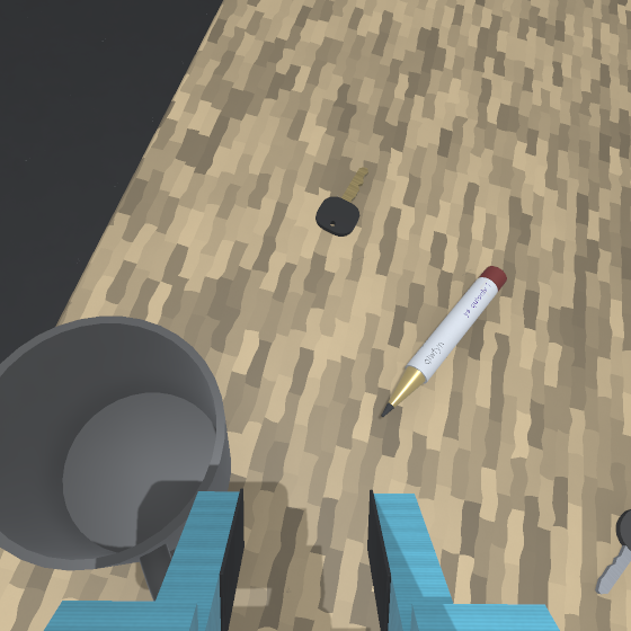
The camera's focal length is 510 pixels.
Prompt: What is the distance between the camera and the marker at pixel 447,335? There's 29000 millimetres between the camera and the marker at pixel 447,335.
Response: I think there's been a mix-up: it looks like 302 millimetres, not 29000 millimetres.

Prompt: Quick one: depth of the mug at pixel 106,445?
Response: The mug at pixel 106,445 sits about 263 millimetres away.

